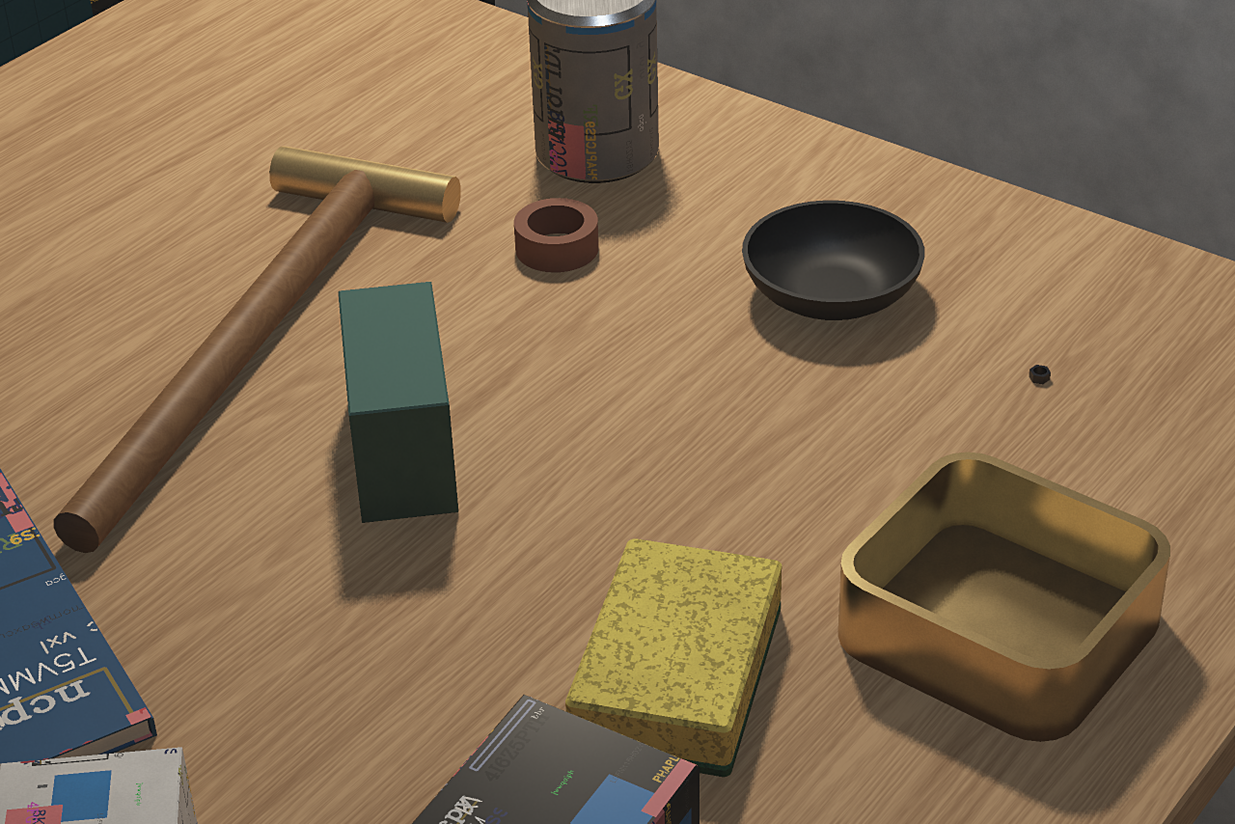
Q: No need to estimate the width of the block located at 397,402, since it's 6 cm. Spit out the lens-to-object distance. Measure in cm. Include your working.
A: True size = 6.0 cm (from the question)
Endpoints: (348, 407), (446, 396)
Size in the image = sqrt((446 - 348)**2 + (407 - 396)**2) = 99 px
Focal length ~ 2330 px
Depth = focal length * true size / size in the image = 2330 * 6.0 / 99 = 141.2 cm
